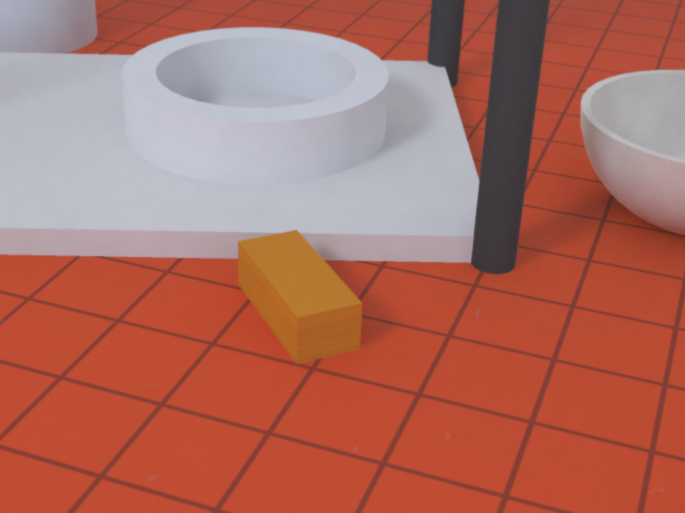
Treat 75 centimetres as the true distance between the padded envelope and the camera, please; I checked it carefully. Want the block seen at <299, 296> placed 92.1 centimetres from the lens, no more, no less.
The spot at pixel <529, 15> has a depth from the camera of 32 centimetres.
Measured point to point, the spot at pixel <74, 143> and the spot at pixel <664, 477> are 24.8 centimetres apart.
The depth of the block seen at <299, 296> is 31.7 centimetres.
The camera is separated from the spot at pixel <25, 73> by 47.8 centimetres.
